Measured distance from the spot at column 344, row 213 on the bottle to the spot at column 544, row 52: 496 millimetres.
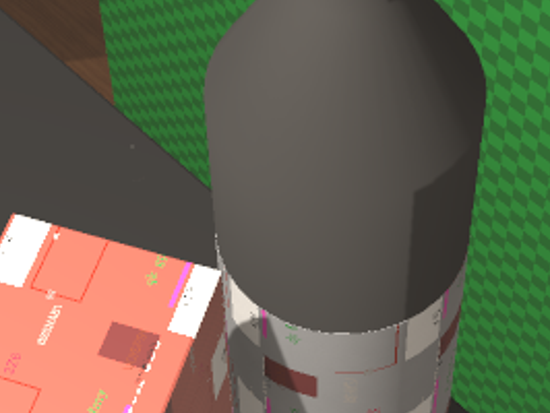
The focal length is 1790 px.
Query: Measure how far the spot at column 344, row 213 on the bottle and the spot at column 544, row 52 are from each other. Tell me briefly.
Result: Straight line: 496 millimetres.
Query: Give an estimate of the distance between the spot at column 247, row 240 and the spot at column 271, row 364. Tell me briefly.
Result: Straight line: 56 millimetres.
